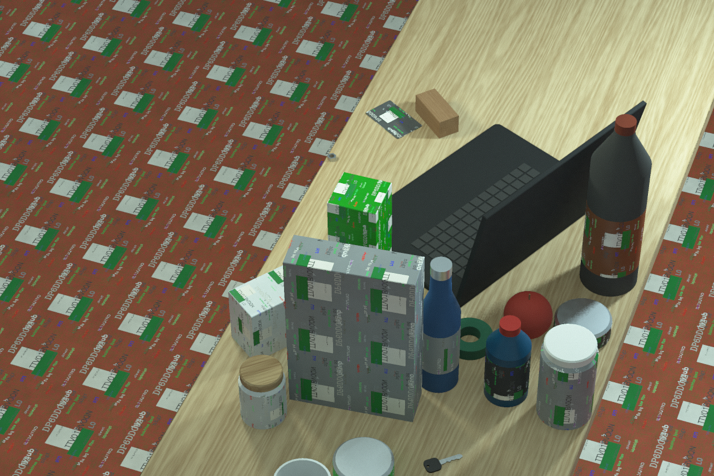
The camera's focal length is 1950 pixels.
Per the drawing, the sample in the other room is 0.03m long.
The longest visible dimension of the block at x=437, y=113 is 0.09m.
